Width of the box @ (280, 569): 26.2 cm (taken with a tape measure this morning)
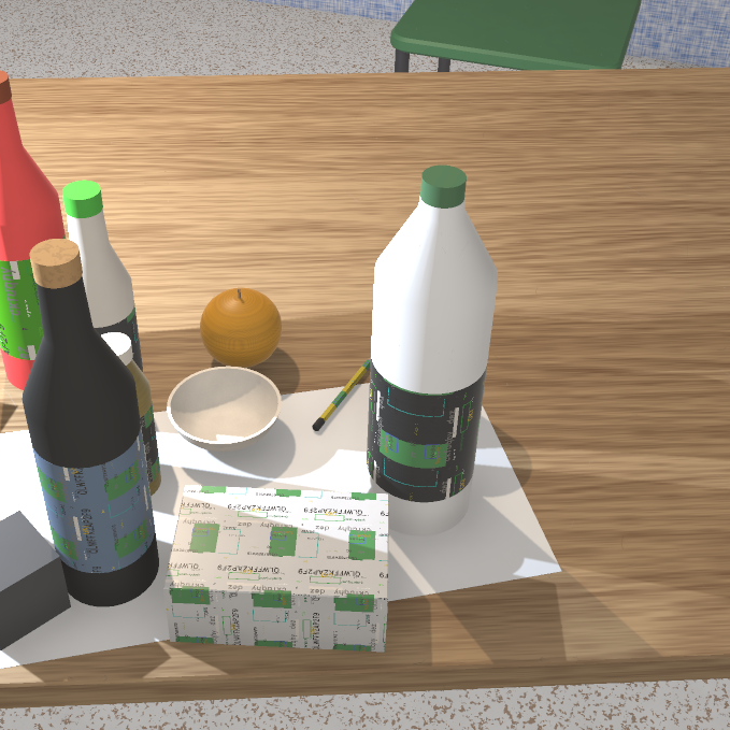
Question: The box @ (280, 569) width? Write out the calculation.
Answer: Actual size: about 26.2 cm (as stated)
There's nothing to calculate: the width is 26.2 cm.
